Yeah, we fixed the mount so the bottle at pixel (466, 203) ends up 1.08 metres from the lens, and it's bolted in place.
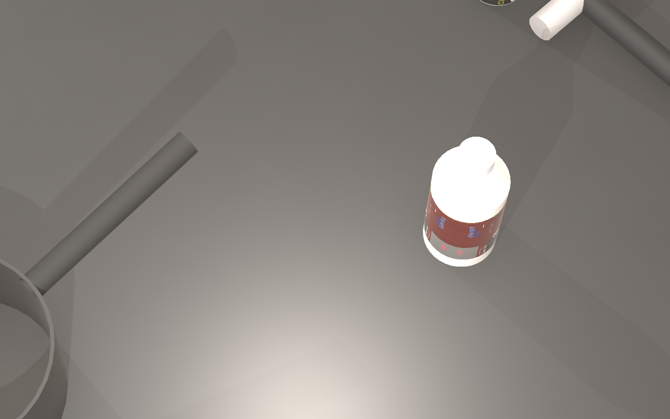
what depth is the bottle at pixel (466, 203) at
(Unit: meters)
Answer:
1.08 metres
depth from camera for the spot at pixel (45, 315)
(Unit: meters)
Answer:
~1.07 metres
